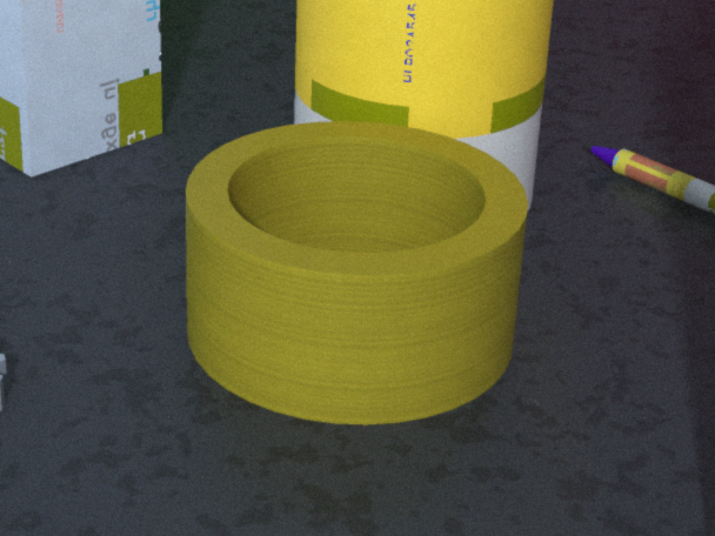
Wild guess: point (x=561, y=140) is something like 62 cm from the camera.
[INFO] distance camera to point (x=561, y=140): 59 cm.
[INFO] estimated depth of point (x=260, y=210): 47 cm.
